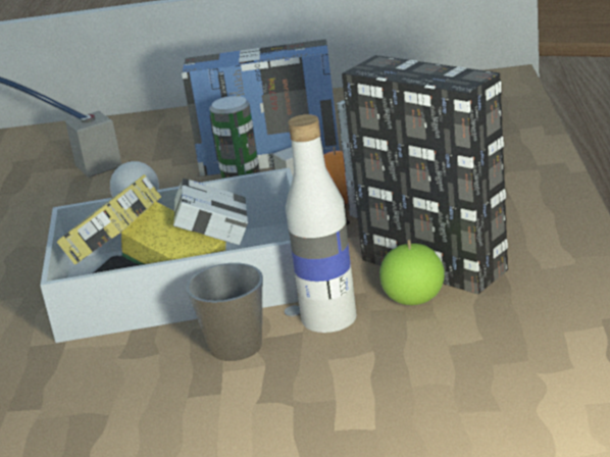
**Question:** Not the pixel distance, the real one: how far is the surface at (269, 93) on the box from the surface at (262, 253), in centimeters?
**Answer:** around 38.4 centimeters

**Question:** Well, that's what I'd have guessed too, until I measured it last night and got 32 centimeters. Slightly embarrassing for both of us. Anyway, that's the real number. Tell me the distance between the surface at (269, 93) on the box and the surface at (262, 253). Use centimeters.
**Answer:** 32 centimeters

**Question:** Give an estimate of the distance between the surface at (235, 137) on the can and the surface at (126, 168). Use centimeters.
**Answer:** around 12.9 centimeters

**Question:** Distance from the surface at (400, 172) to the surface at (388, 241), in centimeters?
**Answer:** around 7.9 centimeters

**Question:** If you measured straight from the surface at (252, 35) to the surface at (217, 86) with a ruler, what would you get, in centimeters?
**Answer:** around 24.7 centimeters

